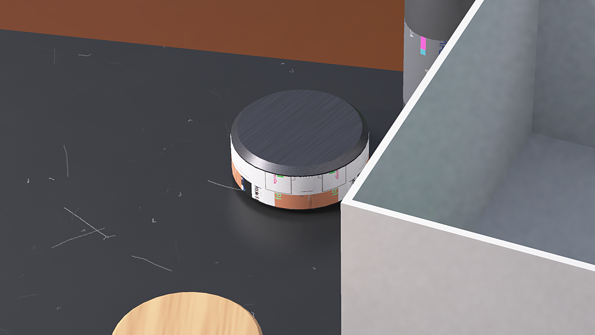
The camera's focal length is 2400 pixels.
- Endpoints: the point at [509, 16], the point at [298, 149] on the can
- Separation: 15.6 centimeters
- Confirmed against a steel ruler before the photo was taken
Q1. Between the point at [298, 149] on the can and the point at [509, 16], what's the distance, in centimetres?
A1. 15.6 cm.

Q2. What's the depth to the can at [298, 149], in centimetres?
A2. Approx. 146 cm.

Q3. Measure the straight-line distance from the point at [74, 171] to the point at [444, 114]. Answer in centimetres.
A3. Approx. 28.3 cm.

